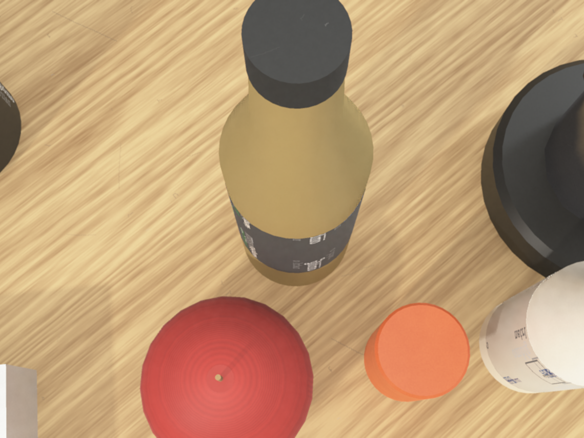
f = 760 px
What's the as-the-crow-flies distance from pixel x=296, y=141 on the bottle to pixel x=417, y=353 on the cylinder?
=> about 151 millimeters
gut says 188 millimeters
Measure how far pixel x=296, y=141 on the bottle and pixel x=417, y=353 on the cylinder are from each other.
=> about 151 millimeters
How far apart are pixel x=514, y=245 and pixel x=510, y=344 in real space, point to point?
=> about 76 millimeters
